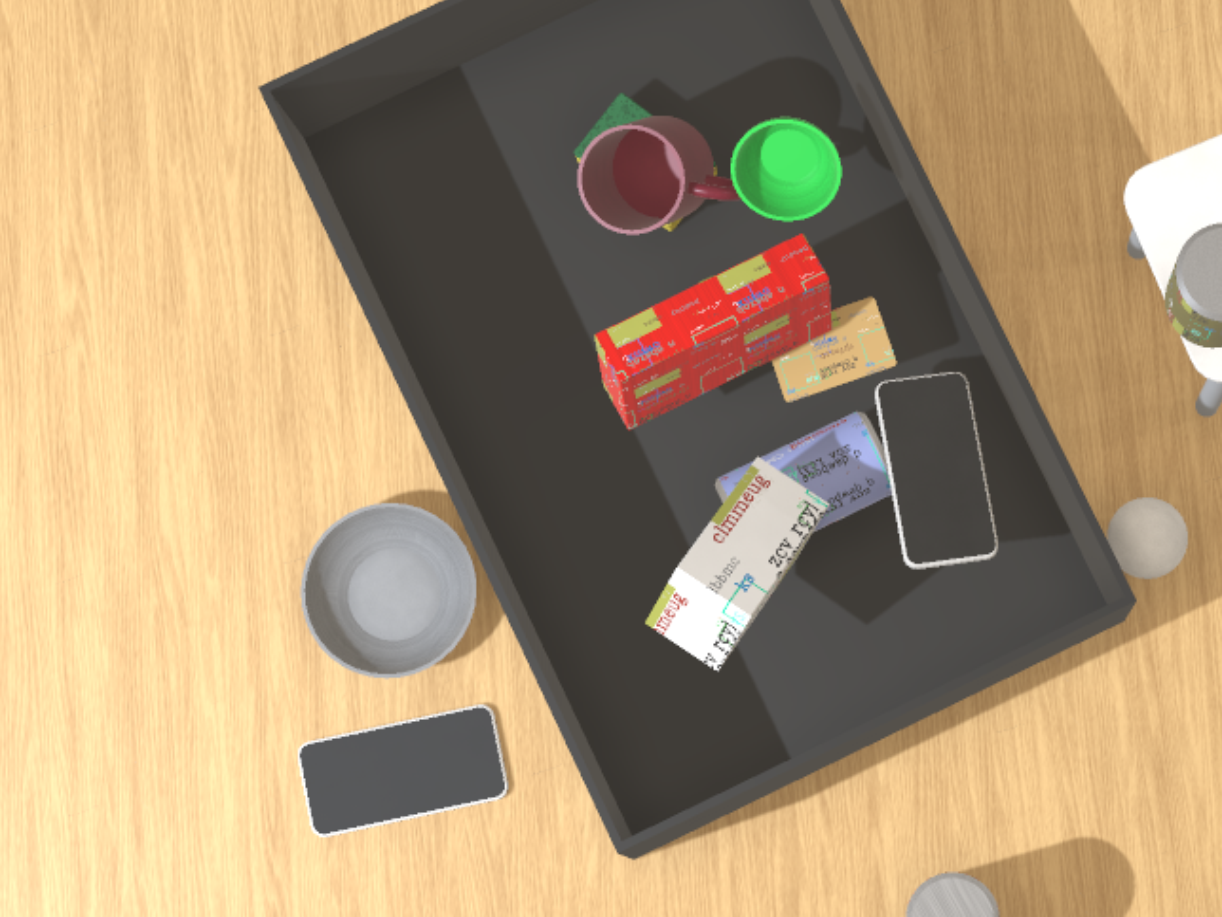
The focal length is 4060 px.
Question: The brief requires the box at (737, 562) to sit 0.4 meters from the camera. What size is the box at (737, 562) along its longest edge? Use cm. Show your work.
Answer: Distance ≈ 285.9 cm
Edge pixels: (679, 644), (793, 481)
Size in pixels = √((793 − 679)² + (644 − 481)²) = 199 px
Physical size = distance × size in pixels ÷ focal length = 285.9 × 199 ÷ 4060 = 14.0 cm
